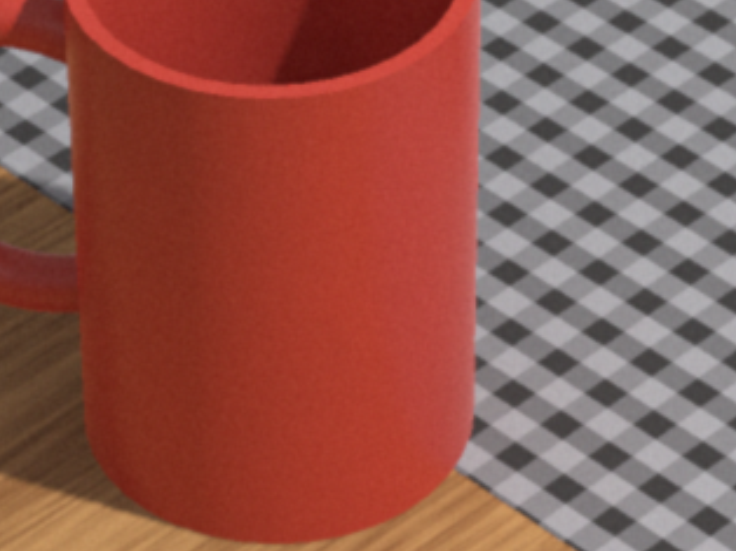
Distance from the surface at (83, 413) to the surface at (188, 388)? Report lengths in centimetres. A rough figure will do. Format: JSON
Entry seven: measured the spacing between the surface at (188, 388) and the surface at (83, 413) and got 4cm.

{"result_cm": 4}

